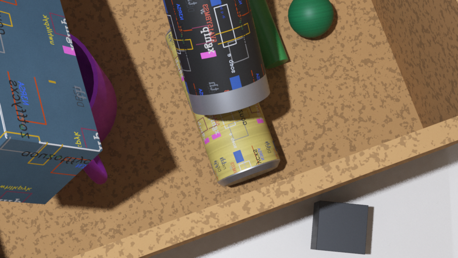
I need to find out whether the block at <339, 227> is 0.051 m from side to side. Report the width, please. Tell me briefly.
About 0.043 m.

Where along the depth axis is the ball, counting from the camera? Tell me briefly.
The ball sits about 0.609 m away.

